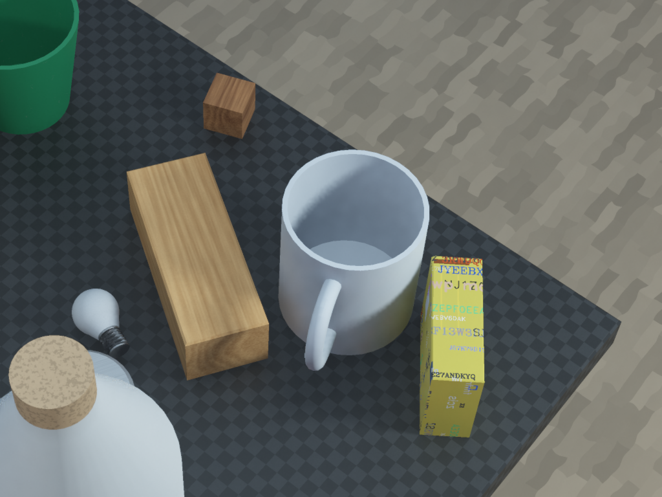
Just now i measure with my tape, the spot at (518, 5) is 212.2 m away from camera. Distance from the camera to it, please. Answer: Roughly 212.2 centimeters. The 212.2 m figure must have the wrong number or unit.
